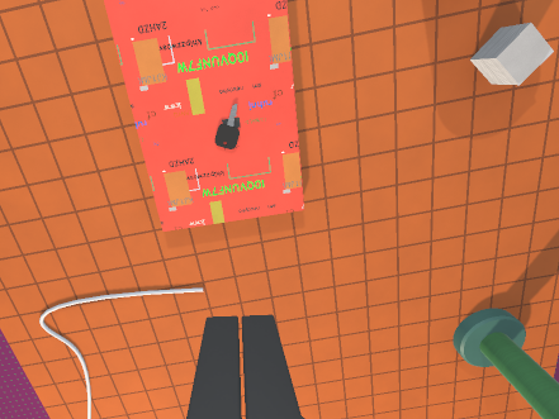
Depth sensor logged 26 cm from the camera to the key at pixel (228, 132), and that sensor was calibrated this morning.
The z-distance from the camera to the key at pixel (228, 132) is 26 cm.
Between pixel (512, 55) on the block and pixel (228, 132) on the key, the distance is 20 cm.
